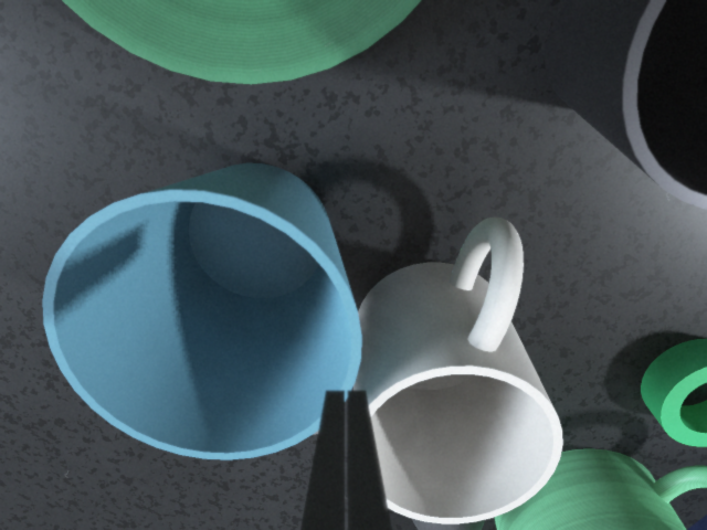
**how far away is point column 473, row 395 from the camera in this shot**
0.238 m

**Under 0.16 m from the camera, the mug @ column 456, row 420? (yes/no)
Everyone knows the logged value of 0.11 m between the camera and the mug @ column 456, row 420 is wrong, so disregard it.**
no

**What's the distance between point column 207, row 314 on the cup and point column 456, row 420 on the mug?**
0.12 m

